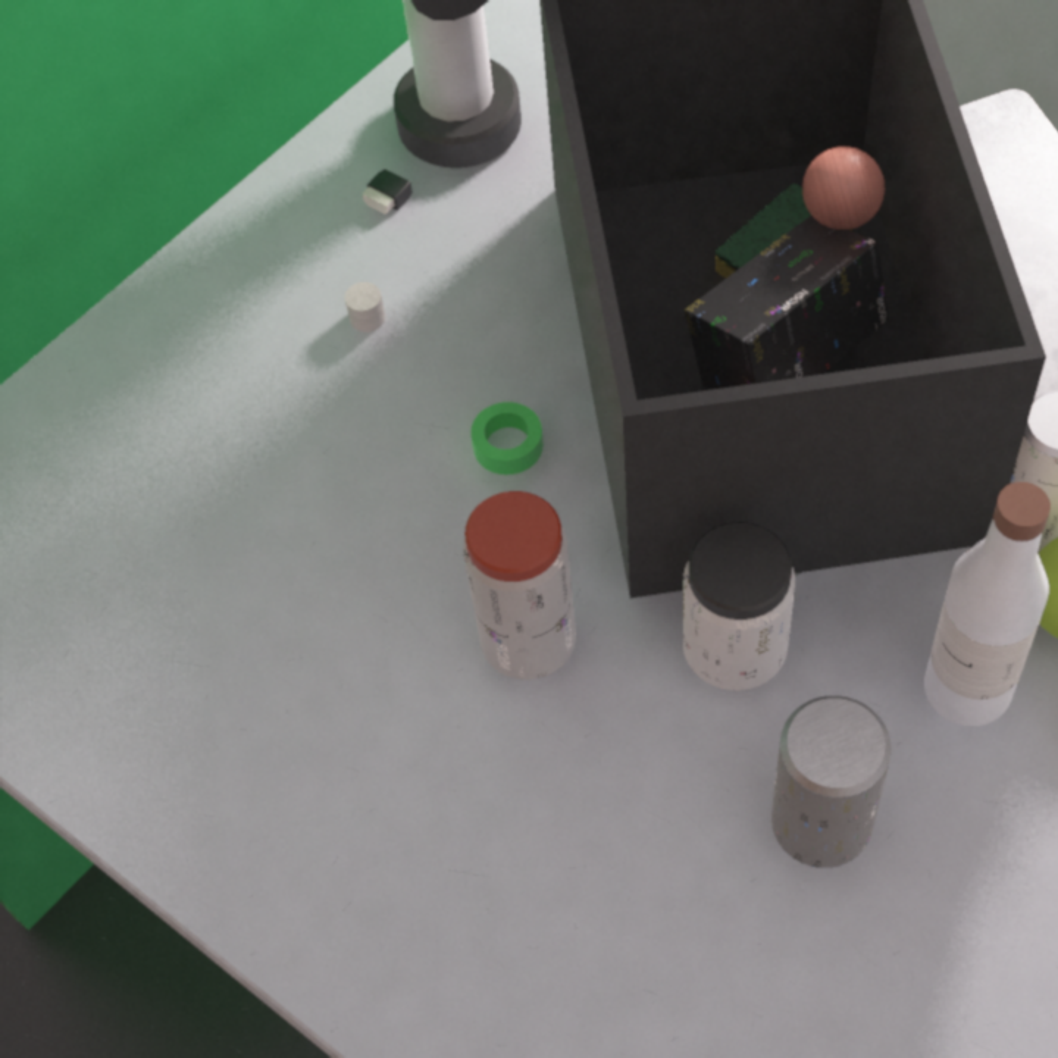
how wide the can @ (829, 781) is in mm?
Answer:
62
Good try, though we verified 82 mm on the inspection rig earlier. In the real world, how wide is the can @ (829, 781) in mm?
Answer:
82
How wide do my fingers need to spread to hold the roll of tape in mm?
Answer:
67
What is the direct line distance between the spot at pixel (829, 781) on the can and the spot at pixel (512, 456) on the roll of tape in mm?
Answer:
495
